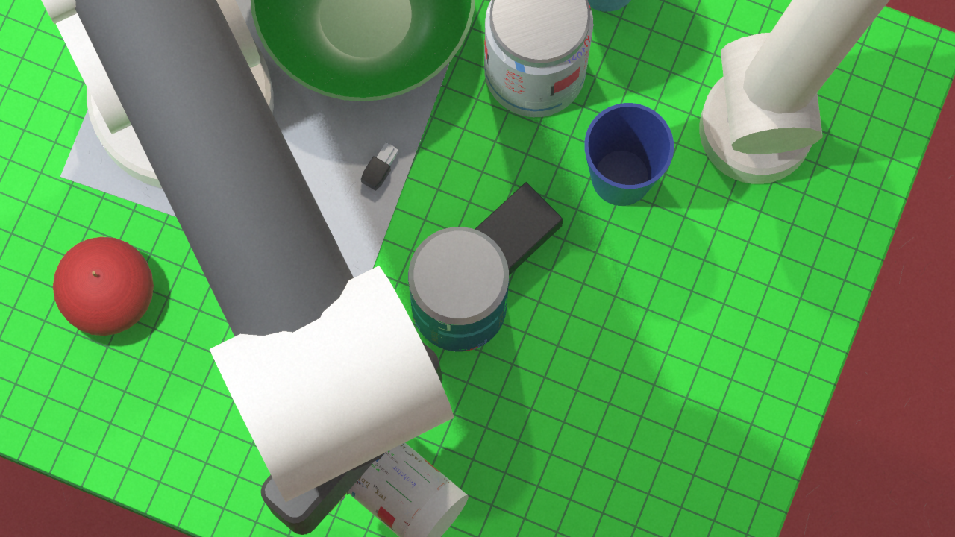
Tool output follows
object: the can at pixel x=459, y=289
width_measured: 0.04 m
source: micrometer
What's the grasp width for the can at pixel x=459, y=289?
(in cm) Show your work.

Real size ≈ 4.0 cm (from the question)
Answer: 4.0 cm
